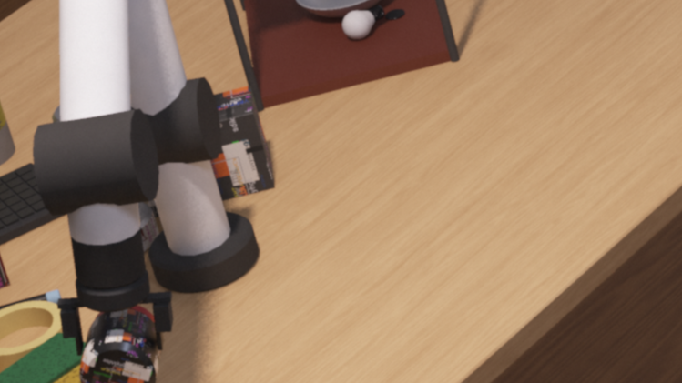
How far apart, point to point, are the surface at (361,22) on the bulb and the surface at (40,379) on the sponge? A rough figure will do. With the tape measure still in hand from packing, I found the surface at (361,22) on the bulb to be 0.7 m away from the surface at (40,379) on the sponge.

From what you told me, 0.7 m.

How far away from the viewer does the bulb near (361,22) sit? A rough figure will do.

It's 3.7 m away.

